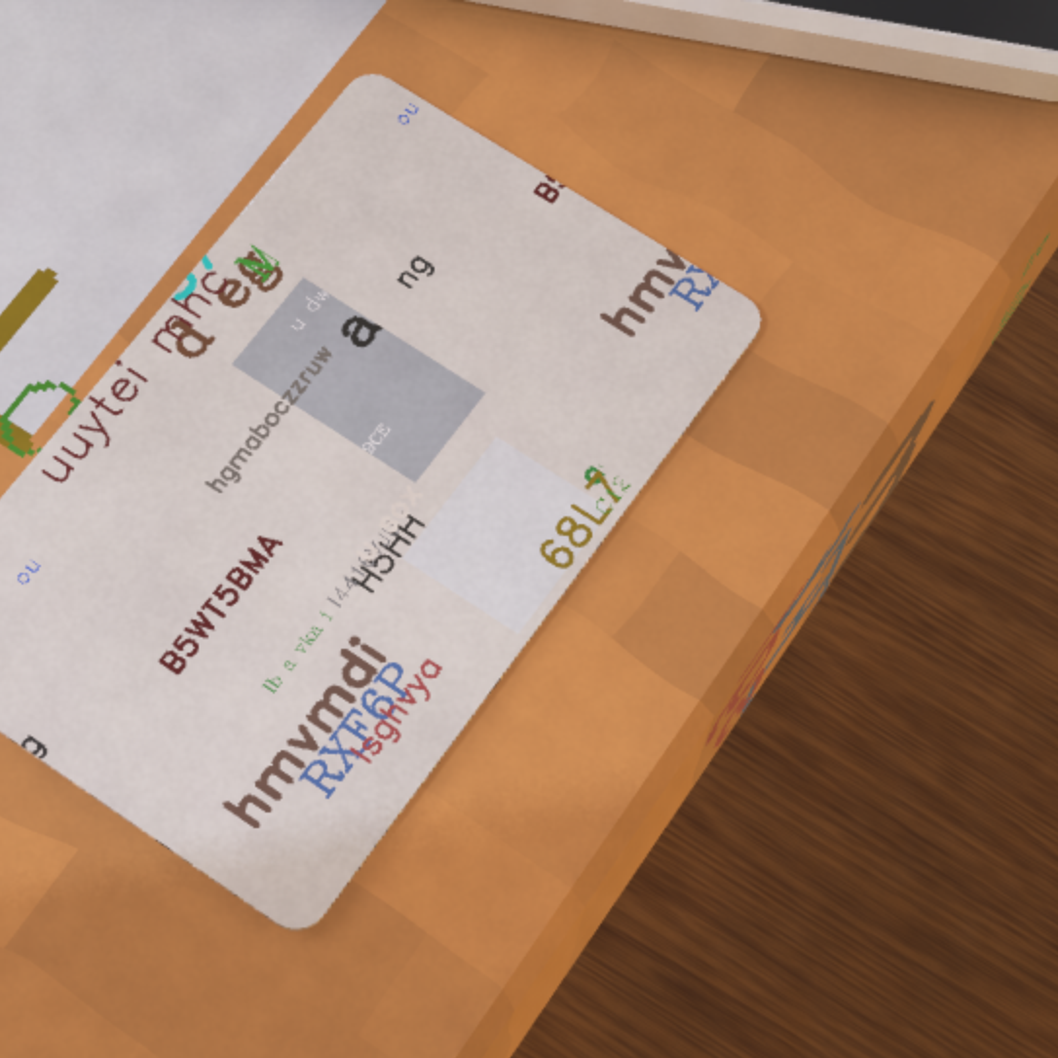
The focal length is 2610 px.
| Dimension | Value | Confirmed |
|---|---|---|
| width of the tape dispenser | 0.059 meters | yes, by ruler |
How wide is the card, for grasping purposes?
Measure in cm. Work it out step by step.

Depth ~ 27.4 cm
Edge pixels: (135, 340), (530, 634)
Span in pixels = sqrt((530 - 135)**2 + (634 - 340)**2) = 492 px
Actual span = depth * span in pixels / focal length = 27.4 * 492 / 2610 = 5.2 cm
